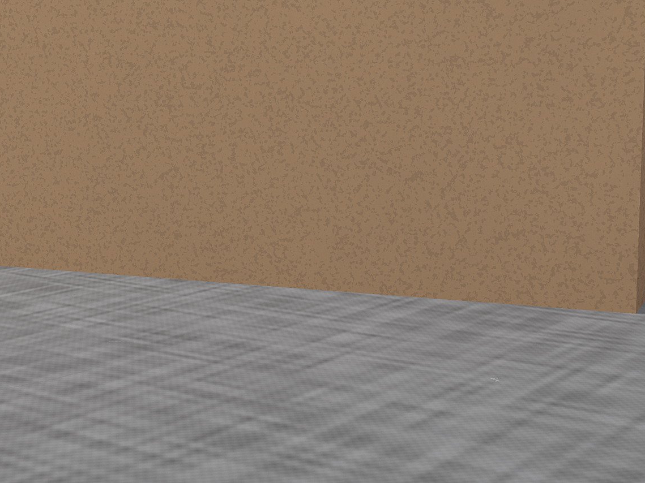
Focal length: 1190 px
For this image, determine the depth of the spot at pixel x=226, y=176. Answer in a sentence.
Along the camera's viewing axis, the spot at pixel x=226, y=176 is 15 inches out.
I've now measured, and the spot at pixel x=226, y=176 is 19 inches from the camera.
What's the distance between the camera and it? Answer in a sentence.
The spot at pixel x=226, y=176 is at a depth of 19 inches.
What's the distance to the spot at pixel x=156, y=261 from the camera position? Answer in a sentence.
The spot at pixel x=156, y=261 has a depth from the camera of 19.7 inches.
